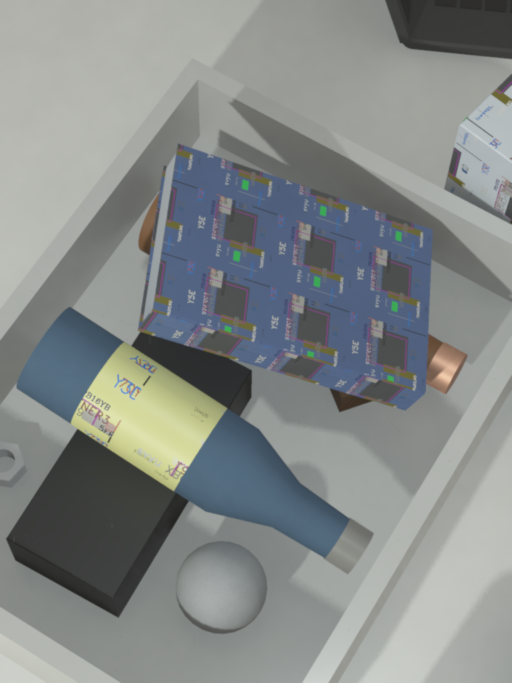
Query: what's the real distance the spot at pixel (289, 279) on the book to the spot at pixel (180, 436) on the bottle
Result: 12.4cm
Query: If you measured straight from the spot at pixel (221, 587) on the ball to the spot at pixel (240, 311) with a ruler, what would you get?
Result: 16.6cm
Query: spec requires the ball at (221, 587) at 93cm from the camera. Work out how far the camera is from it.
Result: 94cm
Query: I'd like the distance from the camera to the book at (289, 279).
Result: 97.3cm
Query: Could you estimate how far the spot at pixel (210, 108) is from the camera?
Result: 109.8cm
